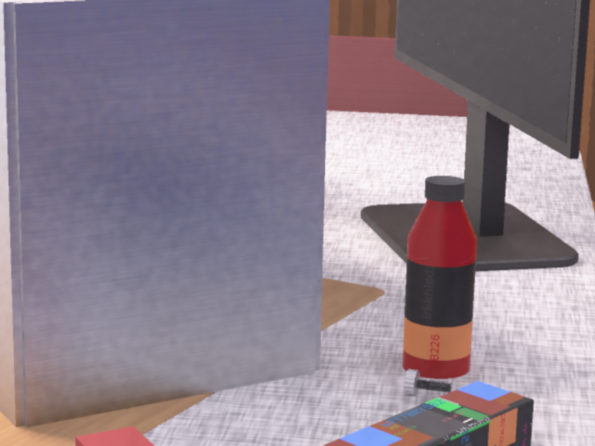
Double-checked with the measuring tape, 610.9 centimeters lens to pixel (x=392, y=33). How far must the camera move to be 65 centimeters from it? 545.9 centimeters
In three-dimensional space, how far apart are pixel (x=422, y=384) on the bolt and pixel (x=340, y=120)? about 120.3 centimeters
